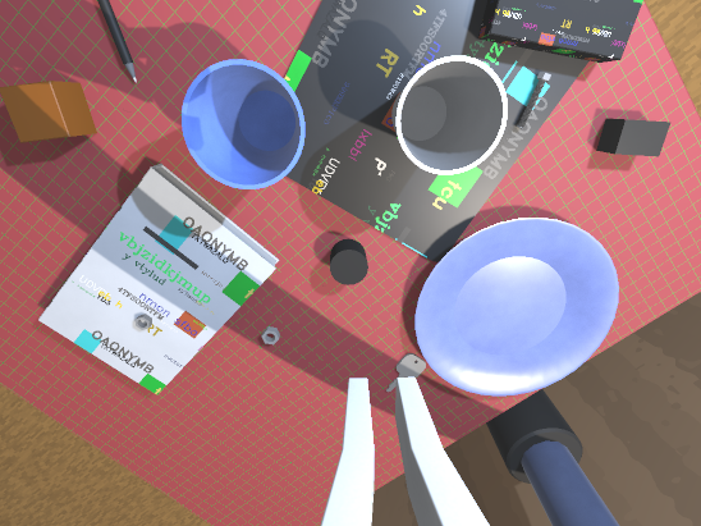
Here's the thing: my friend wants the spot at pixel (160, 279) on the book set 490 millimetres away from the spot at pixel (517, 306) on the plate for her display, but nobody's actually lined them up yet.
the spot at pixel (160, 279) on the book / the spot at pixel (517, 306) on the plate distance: 354 millimetres
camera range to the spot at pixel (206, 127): 278 millimetres
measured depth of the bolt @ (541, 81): 334 millimetres
